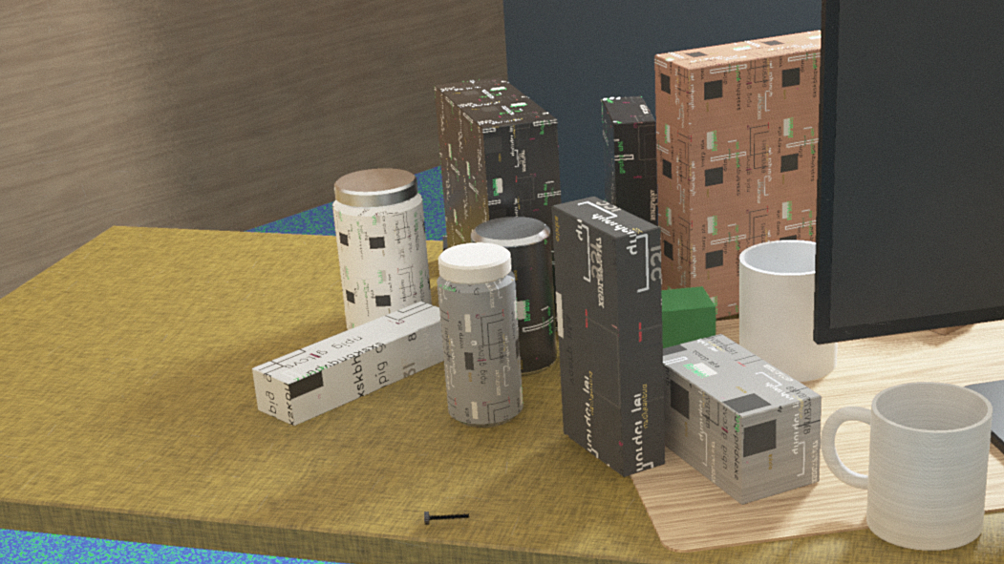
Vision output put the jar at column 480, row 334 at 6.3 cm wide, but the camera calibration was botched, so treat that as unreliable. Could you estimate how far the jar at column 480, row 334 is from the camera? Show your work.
Actual size ~ 5.8 cm
Opposite edges: (443, 338), (518, 332)
Size in pixels = sqrt((518 - 443)**2 + (338 - 332)**2) = 75 px
Focal length ~ 1570 px
Depth = focal length * actual size / size in pixels = 1570 * 5.8 / 75 = 121.4 cm
